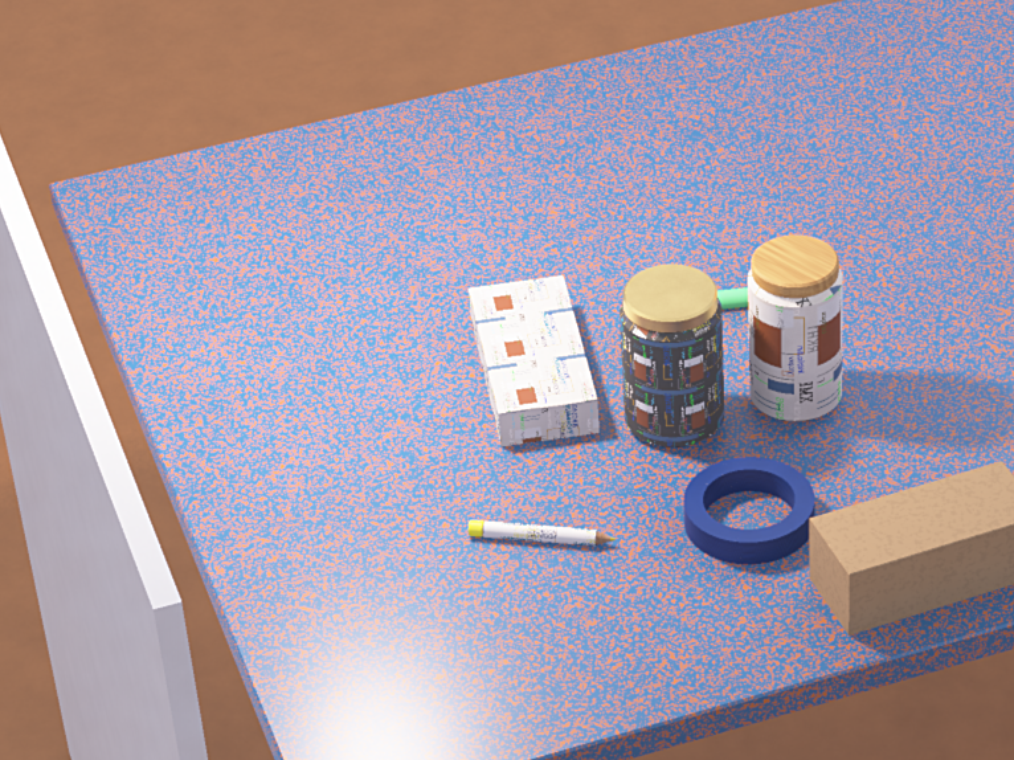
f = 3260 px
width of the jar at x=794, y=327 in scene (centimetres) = 8
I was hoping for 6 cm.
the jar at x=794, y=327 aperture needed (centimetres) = 8
